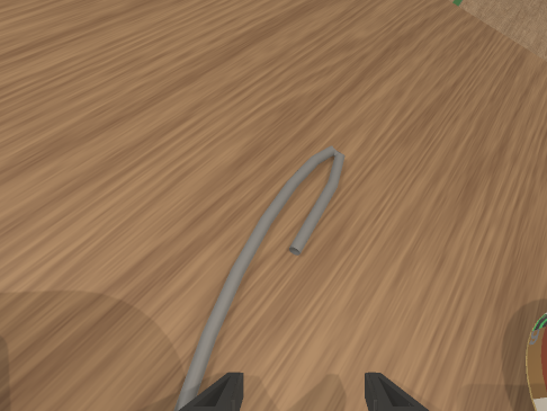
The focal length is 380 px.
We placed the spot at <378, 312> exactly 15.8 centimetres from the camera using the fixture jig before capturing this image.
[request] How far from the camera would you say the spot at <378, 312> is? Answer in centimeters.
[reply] It's 15.8 cm.
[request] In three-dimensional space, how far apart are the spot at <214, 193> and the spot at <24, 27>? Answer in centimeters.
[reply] It comes to 13.4 cm.
